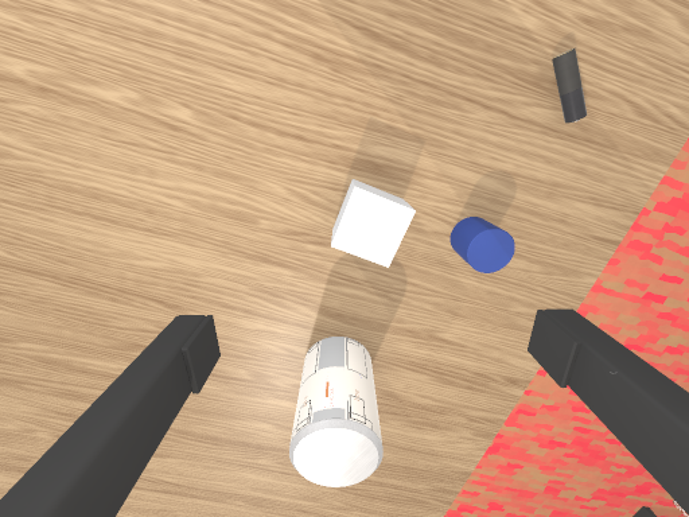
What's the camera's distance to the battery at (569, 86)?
approximately 226 mm

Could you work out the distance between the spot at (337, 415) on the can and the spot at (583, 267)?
approximately 273 mm

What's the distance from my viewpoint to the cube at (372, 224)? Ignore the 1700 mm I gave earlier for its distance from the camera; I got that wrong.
approximately 226 mm

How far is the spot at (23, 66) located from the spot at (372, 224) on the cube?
approximately 295 mm

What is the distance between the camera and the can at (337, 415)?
approximately 225 mm

